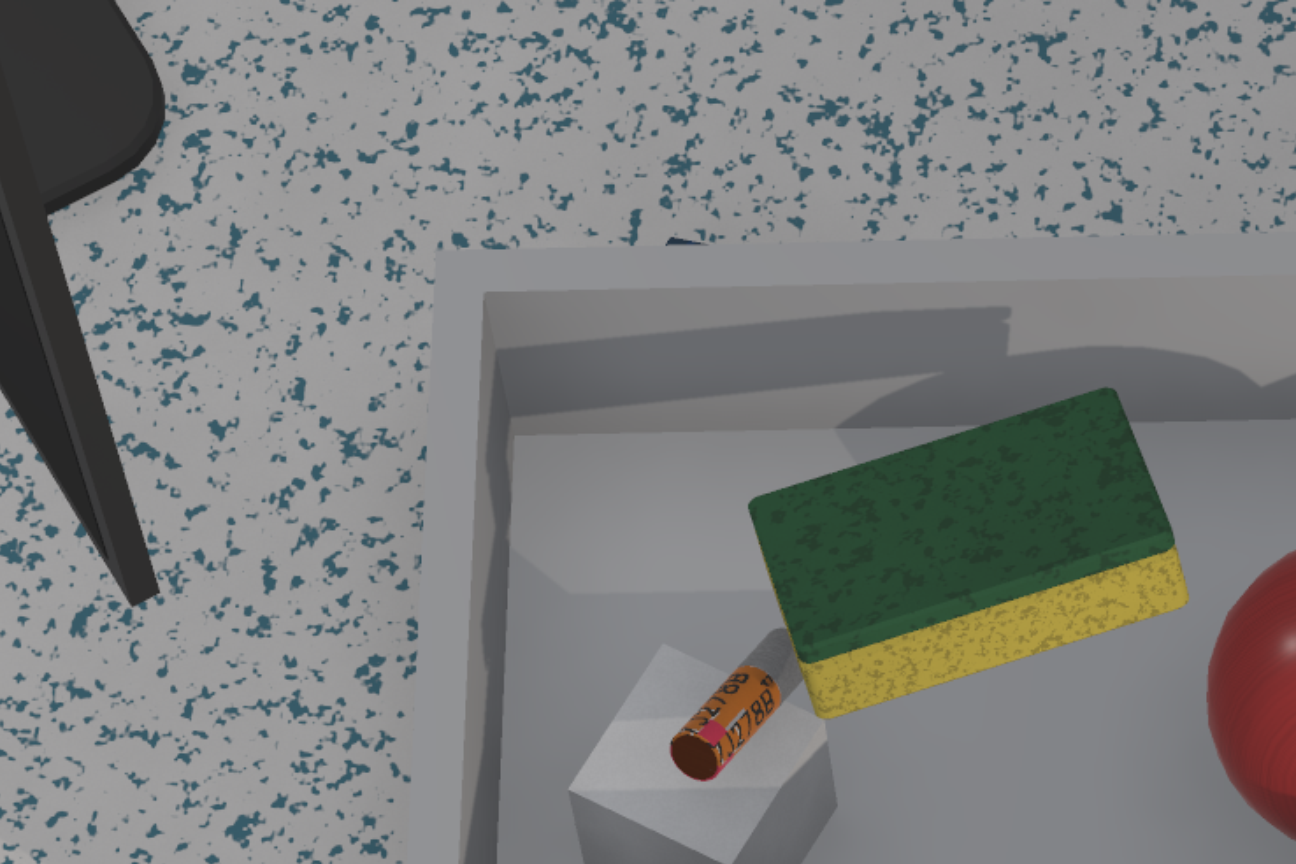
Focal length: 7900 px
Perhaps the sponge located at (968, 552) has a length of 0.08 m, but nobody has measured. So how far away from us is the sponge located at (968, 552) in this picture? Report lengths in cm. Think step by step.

Actual size ~ 9.7 cm
Edge pixels: (781, 611), (1157, 493)
Size in pixels = sqrt((1157 - 781)**2 + (611 - 493)**2) = 394 px
Distance from the camera = focal length * actual size / size in pixels = 7900 * 9.7 / 394 = 194.5 cm
